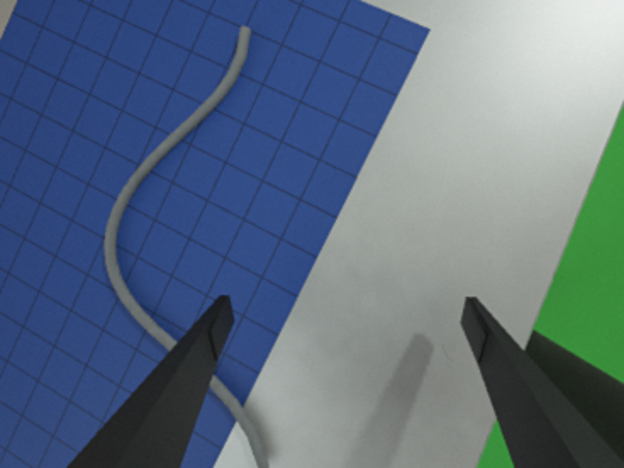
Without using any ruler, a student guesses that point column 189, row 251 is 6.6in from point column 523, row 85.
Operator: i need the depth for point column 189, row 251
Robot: The distance between the lens and point column 189, row 251 is 7.7in.
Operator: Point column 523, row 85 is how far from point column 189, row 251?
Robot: A straight line from point column 189, row 251 to point column 523, row 85 would be 7.8in long.
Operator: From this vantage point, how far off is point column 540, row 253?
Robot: Relative to the camera, point column 540, row 253 sits at a depth of 6.3in.
